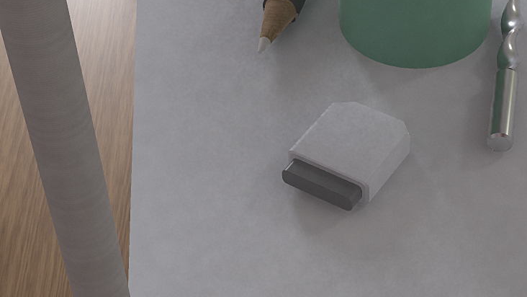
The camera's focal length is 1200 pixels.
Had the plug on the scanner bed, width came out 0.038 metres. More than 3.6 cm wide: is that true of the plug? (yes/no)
yes
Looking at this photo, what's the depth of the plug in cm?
46.4 cm
